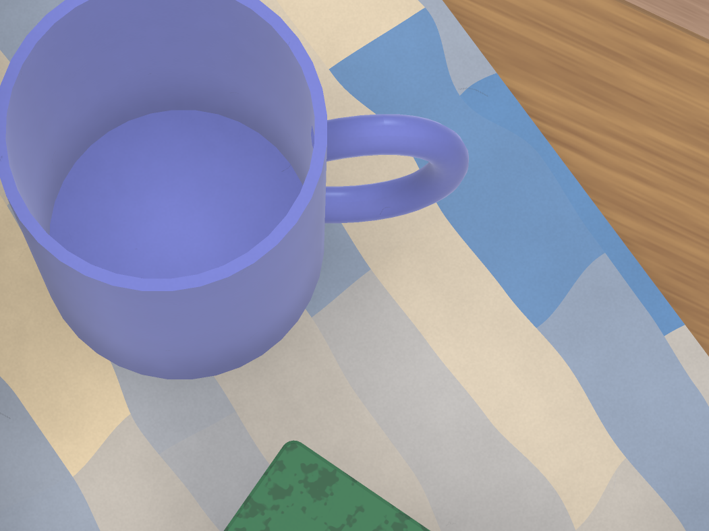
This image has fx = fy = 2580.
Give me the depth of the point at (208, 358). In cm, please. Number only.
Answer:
68.4
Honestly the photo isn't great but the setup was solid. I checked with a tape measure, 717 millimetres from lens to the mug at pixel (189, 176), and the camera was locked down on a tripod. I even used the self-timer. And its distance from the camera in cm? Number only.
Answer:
71.7
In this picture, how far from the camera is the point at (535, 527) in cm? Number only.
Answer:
70
